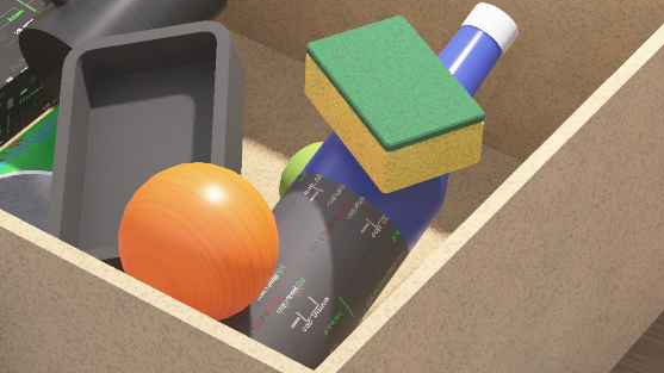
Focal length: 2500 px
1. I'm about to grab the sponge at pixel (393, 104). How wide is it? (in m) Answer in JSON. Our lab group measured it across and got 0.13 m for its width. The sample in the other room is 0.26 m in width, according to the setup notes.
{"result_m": 0.13}
